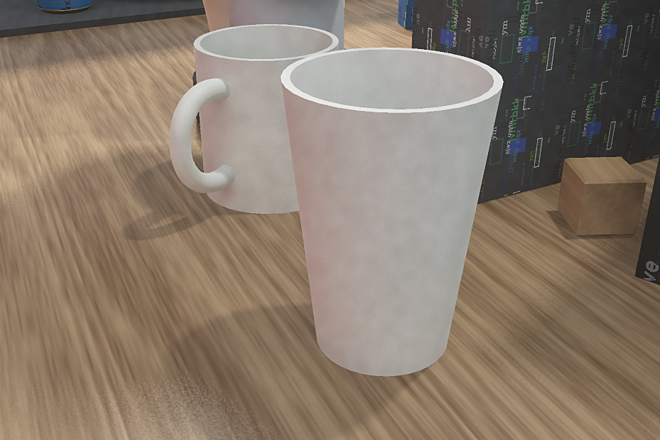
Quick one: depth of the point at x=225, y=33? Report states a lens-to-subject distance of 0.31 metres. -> 0.31 metres
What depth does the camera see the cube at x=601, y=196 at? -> 0.273 metres
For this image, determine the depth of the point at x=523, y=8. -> 0.276 metres
